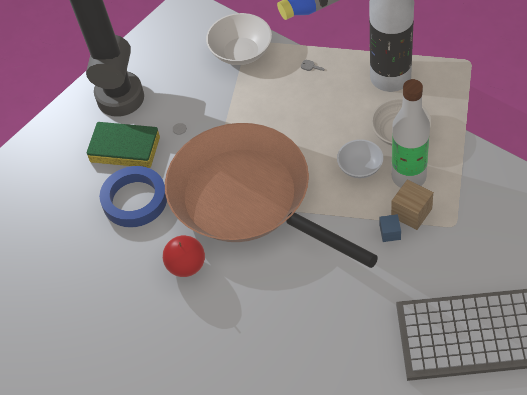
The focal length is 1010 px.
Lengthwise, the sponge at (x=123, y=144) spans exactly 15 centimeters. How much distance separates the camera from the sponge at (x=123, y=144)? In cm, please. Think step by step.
True size ~ 15.0 cm (given)
Opposite edges: (90, 141), (156, 147)
Size in pixels = sqrt((156 - 90)**2 + (147 - 141)**2) = 66 px
Depth = focal length * true size / size in pixels = 1010 * 15.0 / 66 = 229.5 cm
